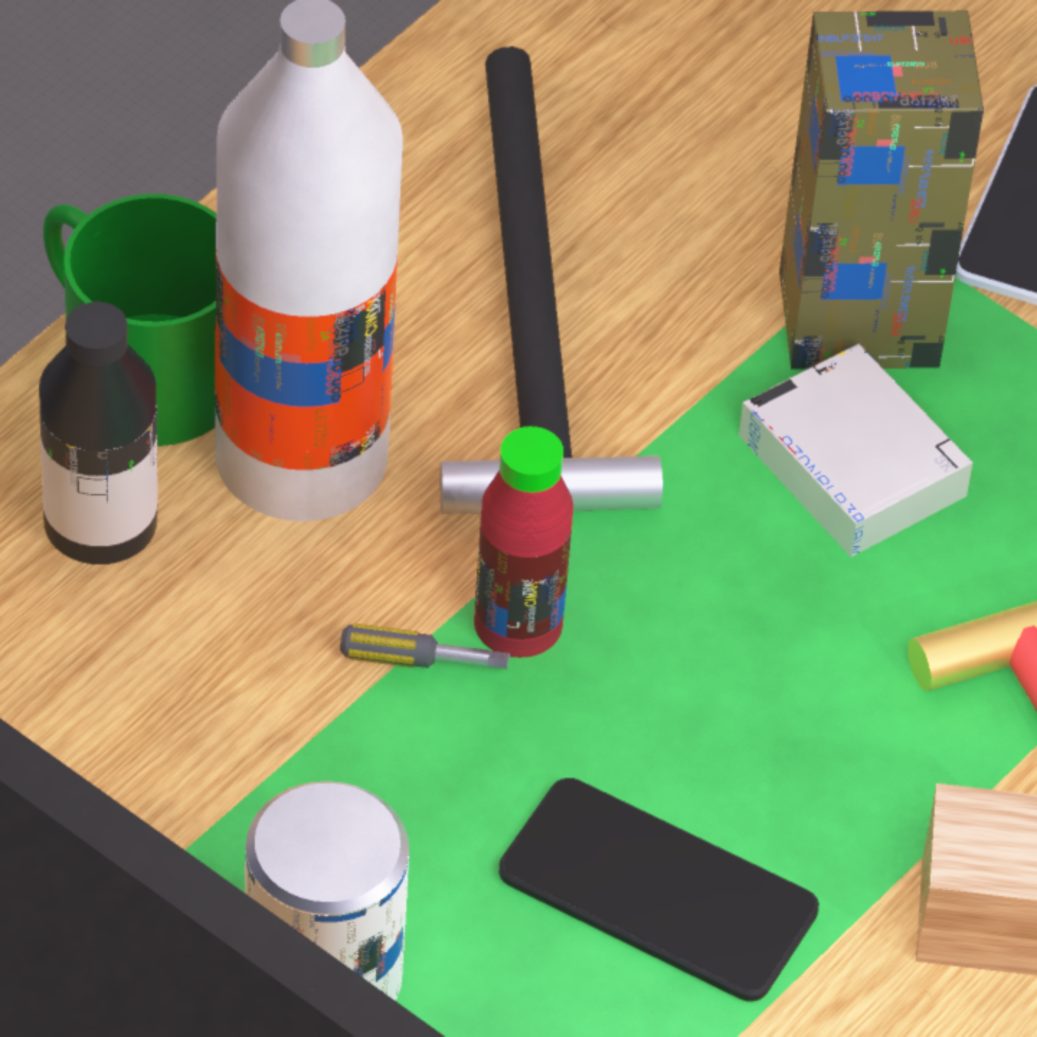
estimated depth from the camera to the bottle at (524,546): 2.46m.
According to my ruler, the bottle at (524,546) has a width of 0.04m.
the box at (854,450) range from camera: 2.4m.
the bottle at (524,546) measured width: 0.04m.
